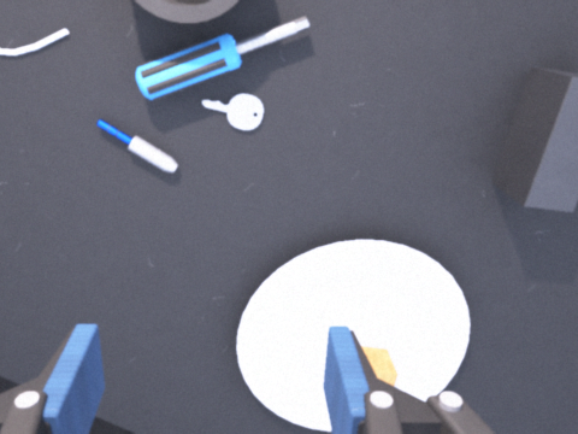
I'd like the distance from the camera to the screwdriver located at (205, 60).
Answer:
36.9 centimetres
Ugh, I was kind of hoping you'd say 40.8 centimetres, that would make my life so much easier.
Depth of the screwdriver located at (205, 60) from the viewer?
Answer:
36.9 centimetres
